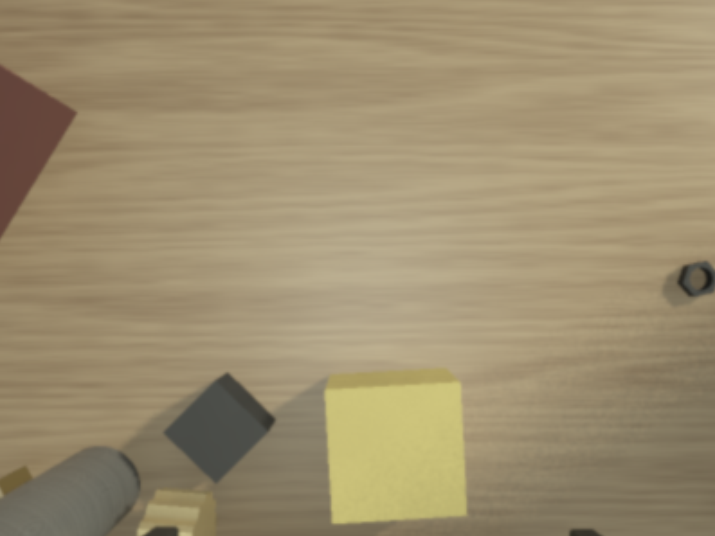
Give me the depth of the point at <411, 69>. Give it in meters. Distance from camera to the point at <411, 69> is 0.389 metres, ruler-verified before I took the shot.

0.389 meters.

